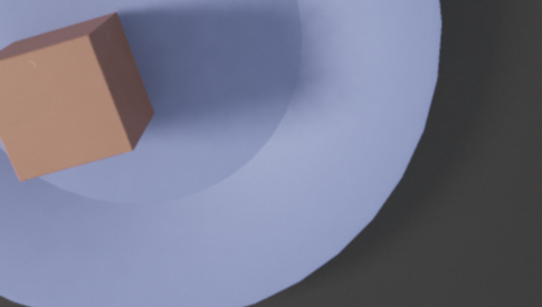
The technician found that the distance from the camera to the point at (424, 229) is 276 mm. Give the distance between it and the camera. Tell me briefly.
The depth at the point at (424, 229) is 276 mm.
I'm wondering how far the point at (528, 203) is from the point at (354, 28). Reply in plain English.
Straight-line distance, the point at (354, 28) to the point at (528, 203): 96 mm.
